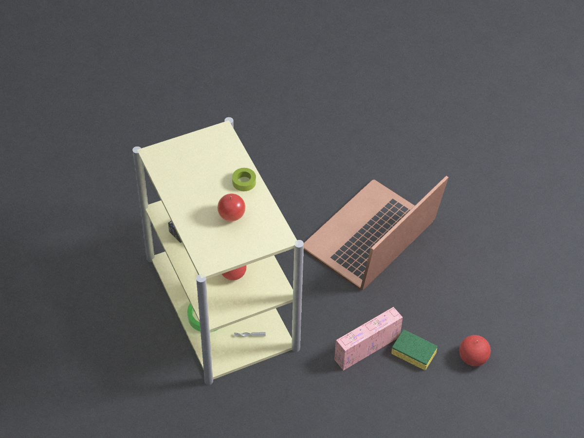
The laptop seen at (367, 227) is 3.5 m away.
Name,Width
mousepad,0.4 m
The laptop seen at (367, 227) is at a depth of 3.5 m.
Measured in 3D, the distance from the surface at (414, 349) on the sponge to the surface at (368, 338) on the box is 0.13 m.
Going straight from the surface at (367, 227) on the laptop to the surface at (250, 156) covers 0.43 m.
